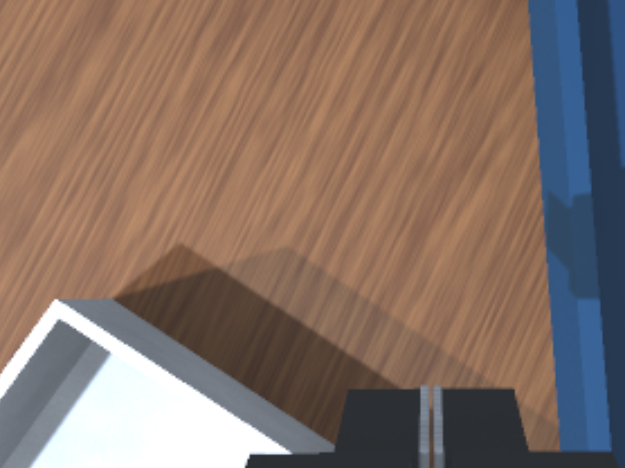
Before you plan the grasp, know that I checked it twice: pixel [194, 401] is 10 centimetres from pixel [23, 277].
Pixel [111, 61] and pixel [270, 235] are 9 centimetres apart.
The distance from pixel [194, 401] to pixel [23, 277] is 10 centimetres.
